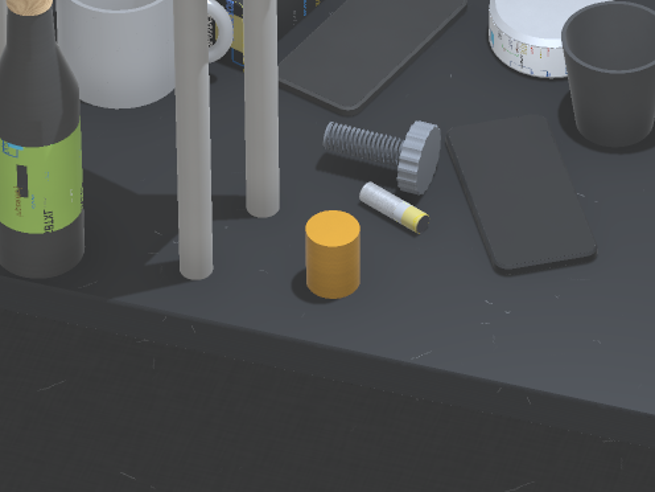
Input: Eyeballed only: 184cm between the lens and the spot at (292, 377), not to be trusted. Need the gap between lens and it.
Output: 590cm.
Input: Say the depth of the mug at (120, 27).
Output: 515cm.
